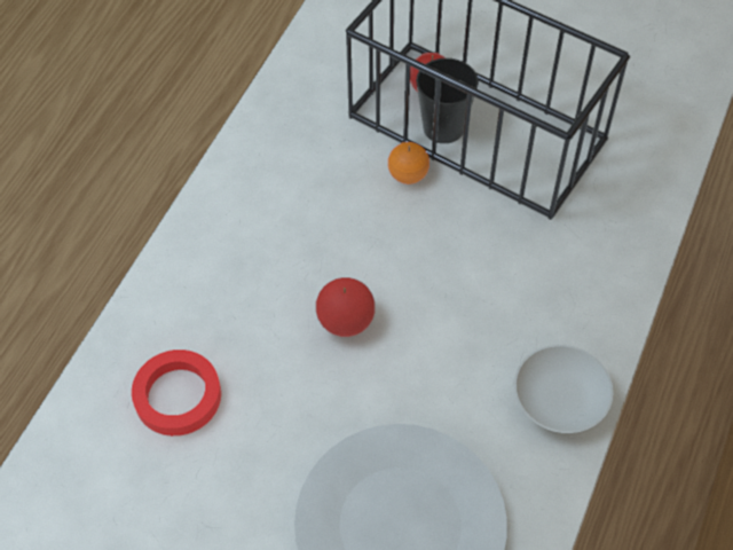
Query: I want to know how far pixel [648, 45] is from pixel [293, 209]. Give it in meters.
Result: Around 0.6 m, point to point.
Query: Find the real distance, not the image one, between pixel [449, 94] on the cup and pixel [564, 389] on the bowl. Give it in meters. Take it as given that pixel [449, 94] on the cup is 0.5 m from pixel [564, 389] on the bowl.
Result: It comes to 0.5 m.
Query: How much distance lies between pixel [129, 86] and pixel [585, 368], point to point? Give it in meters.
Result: Straight line: 1.8 m.
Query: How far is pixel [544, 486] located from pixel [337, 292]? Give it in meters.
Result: Straight line: 0.4 m.
